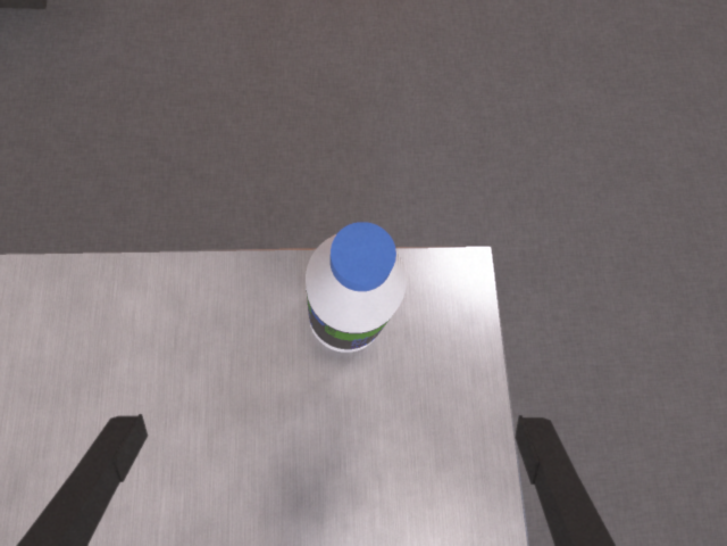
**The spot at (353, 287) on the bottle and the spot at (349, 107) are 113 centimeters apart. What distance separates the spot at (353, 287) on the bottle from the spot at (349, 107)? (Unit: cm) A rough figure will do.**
I'll go with the given 113 centimeters.

